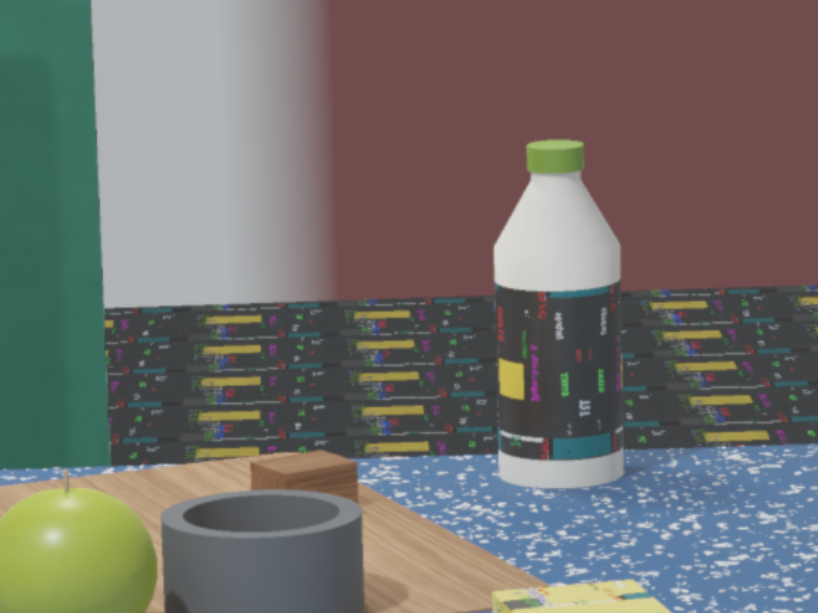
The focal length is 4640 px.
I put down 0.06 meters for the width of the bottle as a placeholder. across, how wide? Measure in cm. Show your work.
Distance from the camera ≈ 246.5 cm
Opposite edges: (496, 315), (620, 312)
Size in pixels = √((620 − 496)² + (315 − 312)²) = 124 px
Real size = distance from the camera × size in pixels ÷ focal length = 246.5 × 124 ÷ 4640 = 6.6 cm
